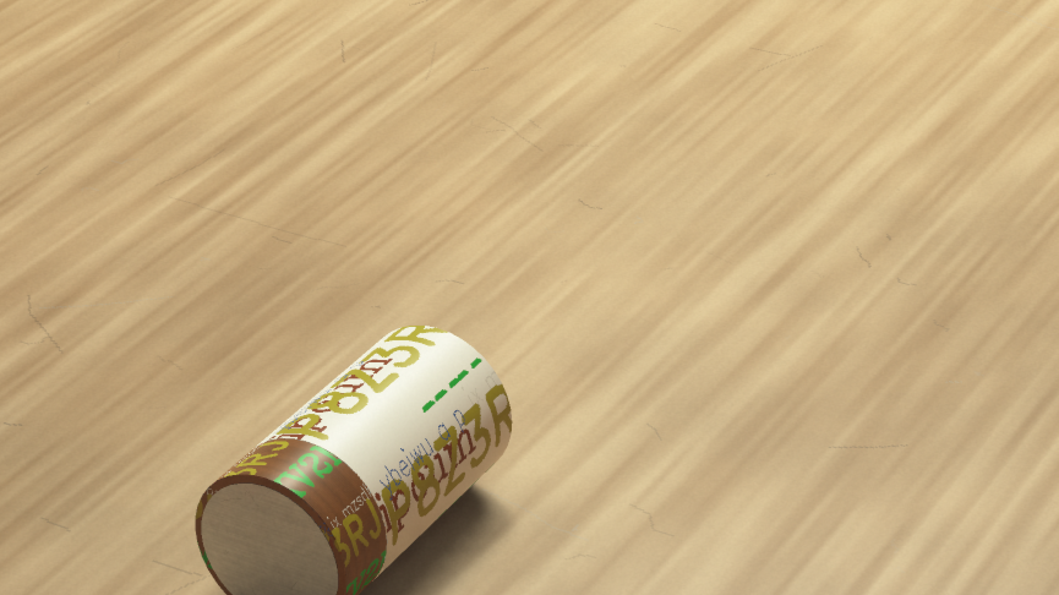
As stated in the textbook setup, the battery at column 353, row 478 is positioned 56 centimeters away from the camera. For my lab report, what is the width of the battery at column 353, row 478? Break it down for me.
Depth ≈ 56.0 cm, as given
Edge pixels: (295, 414), (415, 538)
Size in pixels = √((415 - 295)² + (538 - 414)²) = 173 px
Focal length ≈ 3030 px
True size = depth · size in pixels / focal length = 56.0 · 173 / 3030 = 3.2 cm
